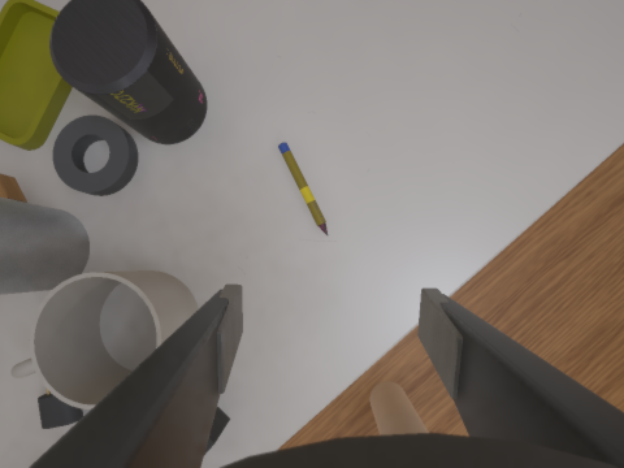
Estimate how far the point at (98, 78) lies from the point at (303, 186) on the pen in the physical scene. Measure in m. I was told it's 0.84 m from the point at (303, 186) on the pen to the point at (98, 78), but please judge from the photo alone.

0.167 m.

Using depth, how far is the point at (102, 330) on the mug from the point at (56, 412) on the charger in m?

0.069 m.

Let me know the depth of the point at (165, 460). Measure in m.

0.077 m.

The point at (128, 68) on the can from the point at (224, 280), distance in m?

0.179 m.

